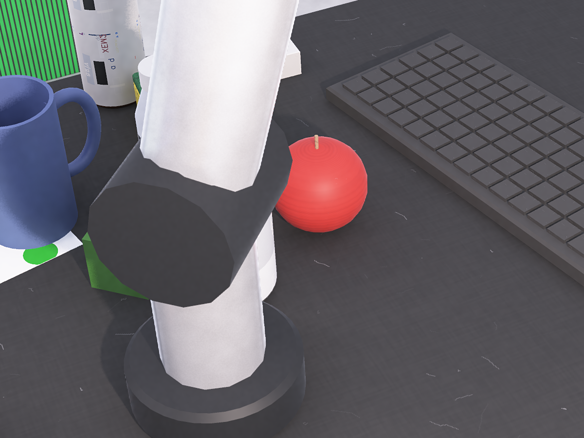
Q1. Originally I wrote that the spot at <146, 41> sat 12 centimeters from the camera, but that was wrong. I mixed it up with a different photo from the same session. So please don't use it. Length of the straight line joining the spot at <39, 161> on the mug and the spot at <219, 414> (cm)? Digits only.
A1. 23.9

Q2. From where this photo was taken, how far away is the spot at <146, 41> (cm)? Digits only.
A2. 269.3

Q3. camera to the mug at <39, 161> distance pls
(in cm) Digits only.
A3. 85.9

